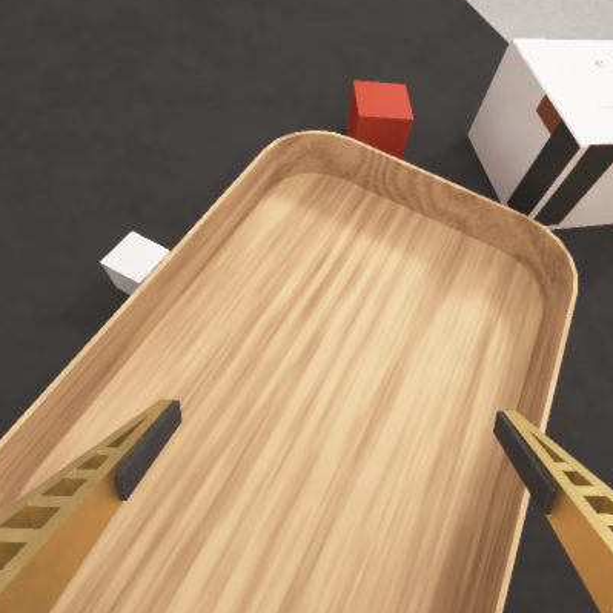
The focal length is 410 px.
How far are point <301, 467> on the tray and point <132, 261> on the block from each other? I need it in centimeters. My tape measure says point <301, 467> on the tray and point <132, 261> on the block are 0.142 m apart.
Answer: 14.2 centimeters, going by the figure you gave.
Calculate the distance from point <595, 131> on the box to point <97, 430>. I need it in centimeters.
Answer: I get 32.1 centimeters.
